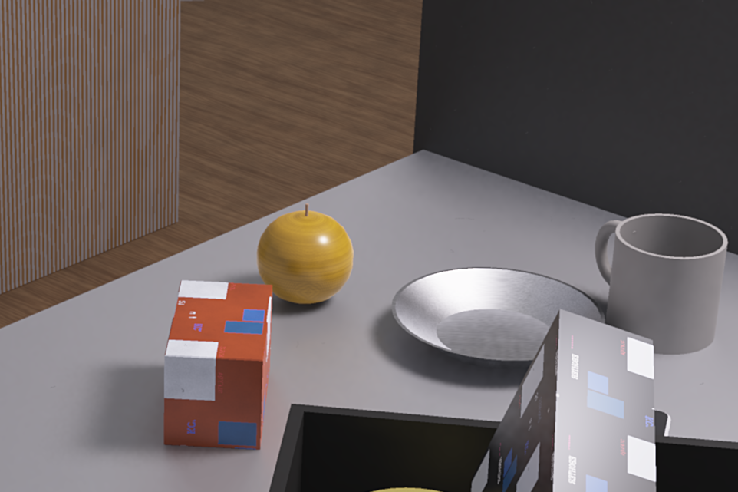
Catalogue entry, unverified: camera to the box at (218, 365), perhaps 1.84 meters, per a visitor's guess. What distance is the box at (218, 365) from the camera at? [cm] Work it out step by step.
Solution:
True size: about 7.6 cm
Edges: (164, 362), (269, 367)
Size in the image = sqrt((269 - 164)^2 + (367 - 362)^2) = 105 px
Focal length: about 2140 px
Depth = focal length * true size / size in the image = 2140 * 7.6 / 105 = 154.9 cm
